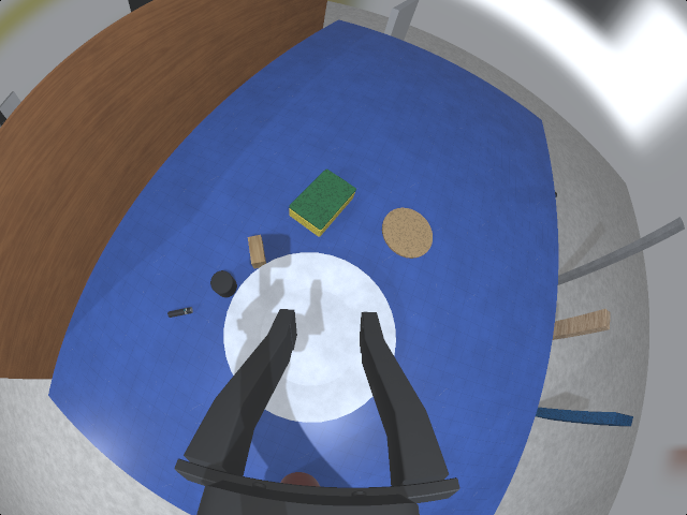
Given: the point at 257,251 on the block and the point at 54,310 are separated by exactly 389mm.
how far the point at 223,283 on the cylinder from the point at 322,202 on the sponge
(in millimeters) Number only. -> 165
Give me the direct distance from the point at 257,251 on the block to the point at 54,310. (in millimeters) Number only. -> 389
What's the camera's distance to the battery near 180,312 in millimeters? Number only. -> 287
